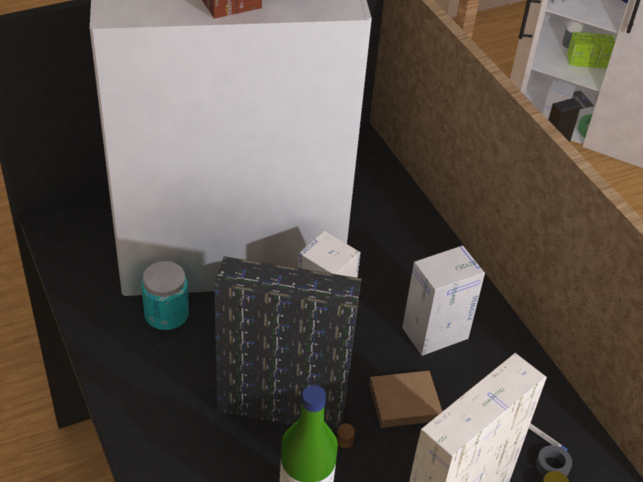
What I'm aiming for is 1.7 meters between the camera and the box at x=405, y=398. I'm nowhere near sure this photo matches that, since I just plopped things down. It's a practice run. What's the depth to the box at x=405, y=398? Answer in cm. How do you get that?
Actual span: about 10.4 cm
Opposite edges: (373, 402), (437, 395)
Span in pixels = sqrt((437 - 373)^2 + (402 - 395)^2) = 64 px
Focal length: about 1040 px
Depth = focal length * actual span / span in pixels = 1040 * 10.4 / 64 = 169.0 cm
